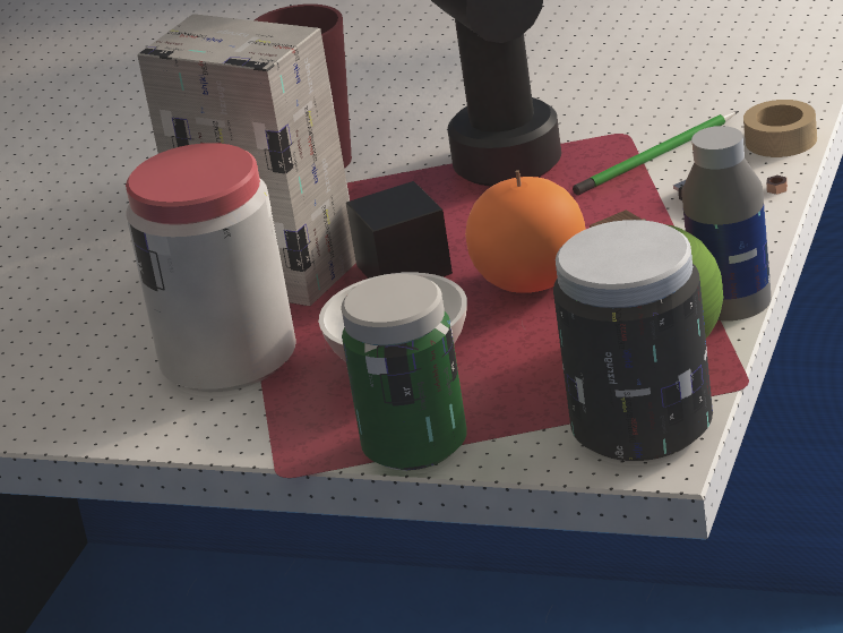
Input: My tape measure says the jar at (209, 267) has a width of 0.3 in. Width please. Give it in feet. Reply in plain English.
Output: I think there's been a mix-up: it looks like 0.3 ft, not 0.3 in.
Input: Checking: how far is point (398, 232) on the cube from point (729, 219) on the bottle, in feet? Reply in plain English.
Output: That's roughly 0.7 ft.
